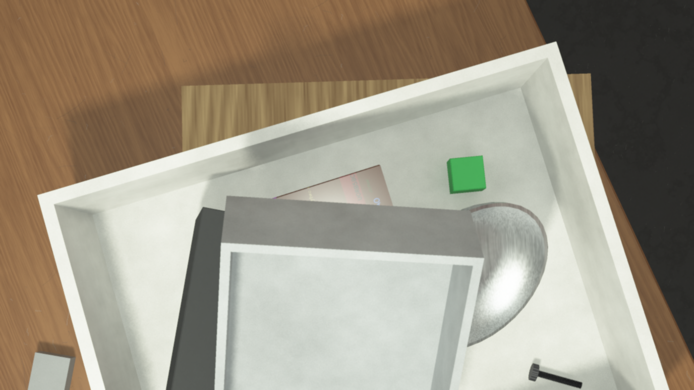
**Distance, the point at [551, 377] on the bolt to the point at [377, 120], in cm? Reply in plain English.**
Somewhere around 25.8 cm.

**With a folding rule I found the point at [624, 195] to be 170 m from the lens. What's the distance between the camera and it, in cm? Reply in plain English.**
That 170 m doesn't fit this picture. I'd estimate 171.5 cm.

